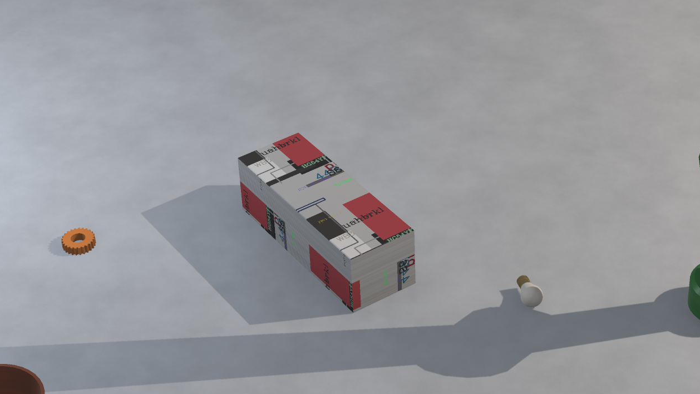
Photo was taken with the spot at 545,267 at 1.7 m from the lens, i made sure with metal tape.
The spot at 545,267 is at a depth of 1.7 m.
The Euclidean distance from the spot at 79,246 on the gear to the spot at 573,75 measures 0.6 m.
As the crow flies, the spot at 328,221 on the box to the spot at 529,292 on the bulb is 0.2 m.
